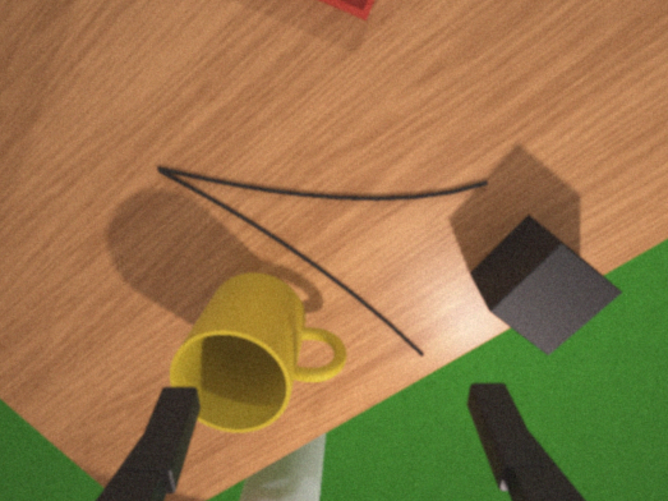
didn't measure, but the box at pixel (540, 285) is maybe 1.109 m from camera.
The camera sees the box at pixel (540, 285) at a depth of 0.302 m.
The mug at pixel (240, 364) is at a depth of 0.393 m.
